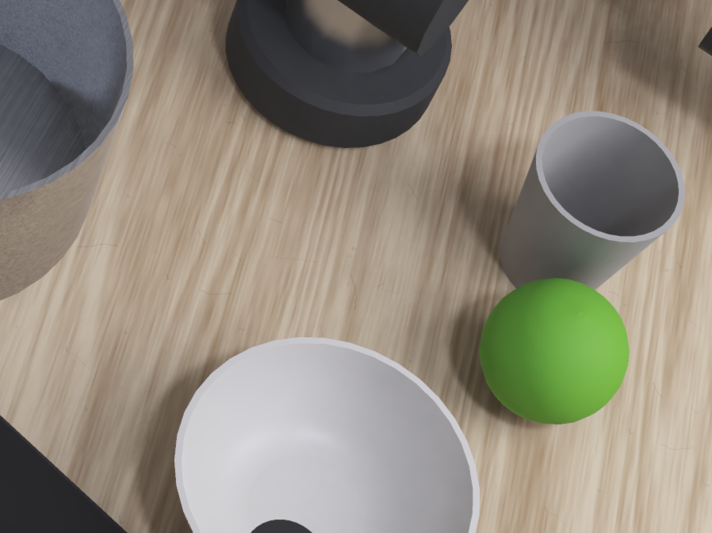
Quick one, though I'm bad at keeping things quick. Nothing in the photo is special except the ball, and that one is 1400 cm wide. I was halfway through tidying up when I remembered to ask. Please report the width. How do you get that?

1400 cm can't be right, so I'll go by the picture.
Depth ≈ 84.5 cm
Edges: (481, 360), (627, 342)
Apparent size = √((627 - 481)² + (360 - 342)²) = 147 px
Focal length ≈ 1890 px
Physical size = depth · apparent size / focal length = 84.5 · 147 / 1890 = 6.6 cm
